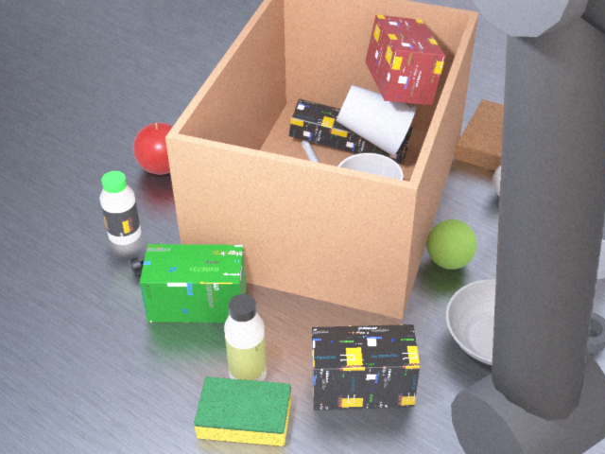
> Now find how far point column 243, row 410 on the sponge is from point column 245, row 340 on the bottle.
About 3.1 inches
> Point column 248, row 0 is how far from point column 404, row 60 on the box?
About 25 inches
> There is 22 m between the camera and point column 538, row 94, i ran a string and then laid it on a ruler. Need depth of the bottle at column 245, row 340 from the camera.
About 38.1 inches
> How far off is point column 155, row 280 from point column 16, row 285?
About 8.6 inches
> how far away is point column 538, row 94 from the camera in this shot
That 22 m doesn't fit this picture. I'd estimate 21.6 inches.
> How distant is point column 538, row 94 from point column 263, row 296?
About 25.3 inches
